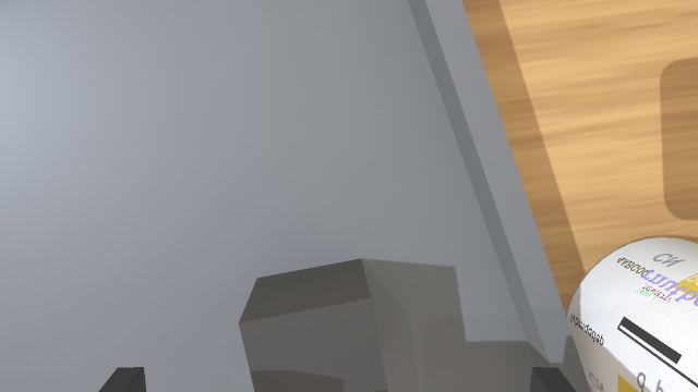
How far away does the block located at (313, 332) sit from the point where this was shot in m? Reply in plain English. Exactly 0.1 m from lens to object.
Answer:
0.1 m.
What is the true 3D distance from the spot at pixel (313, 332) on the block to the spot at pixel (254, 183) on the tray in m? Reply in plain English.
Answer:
0.04 m
